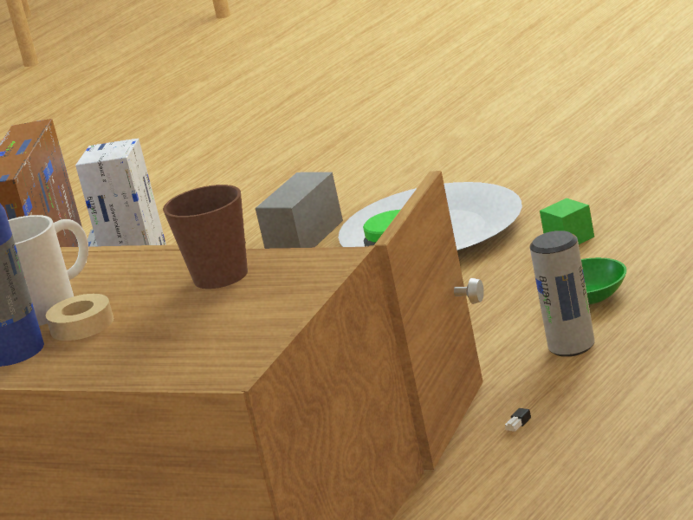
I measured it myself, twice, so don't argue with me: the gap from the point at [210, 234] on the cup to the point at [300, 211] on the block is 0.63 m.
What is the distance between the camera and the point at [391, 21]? The depth of the point at [391, 21] is 3.07 m.
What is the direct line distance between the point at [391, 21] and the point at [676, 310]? The segment joining the point at [391, 21] and the point at [676, 310] has a length of 1.23 m.
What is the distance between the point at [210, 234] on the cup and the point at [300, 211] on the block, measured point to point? The direct distance between the point at [210, 234] on the cup and the point at [300, 211] on the block works out to 0.63 m.
